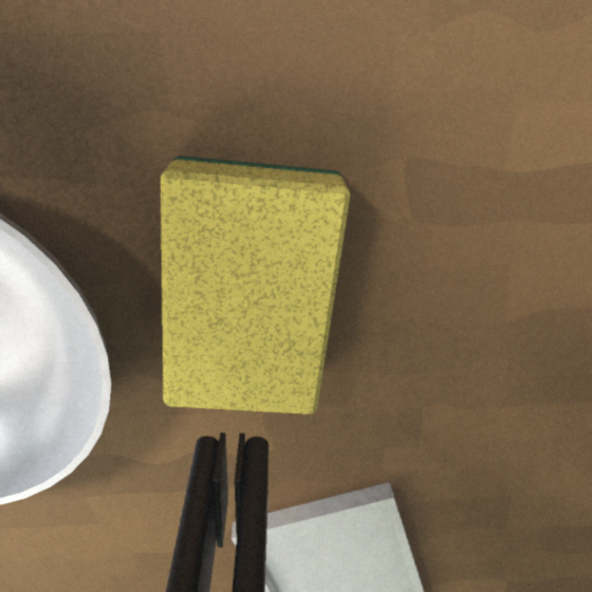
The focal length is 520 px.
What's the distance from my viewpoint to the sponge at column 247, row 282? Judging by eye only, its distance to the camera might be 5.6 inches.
Approx. 7.4 inches.
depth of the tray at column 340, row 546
Approx. 11.4 inches.
